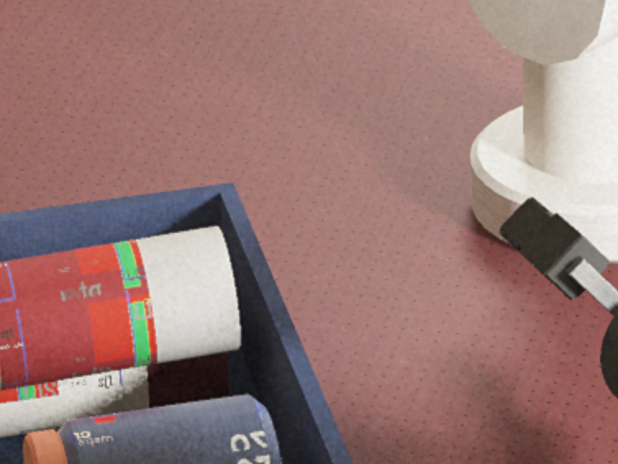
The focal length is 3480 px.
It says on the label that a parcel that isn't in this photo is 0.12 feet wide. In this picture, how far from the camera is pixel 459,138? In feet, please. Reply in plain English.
The camera sees pixel 459,138 at a depth of 6.5 feet.
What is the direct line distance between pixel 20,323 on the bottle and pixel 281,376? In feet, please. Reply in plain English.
The 3D distance between pixel 20,323 on the bottle and pixel 281,376 comes to 0.4 feet.
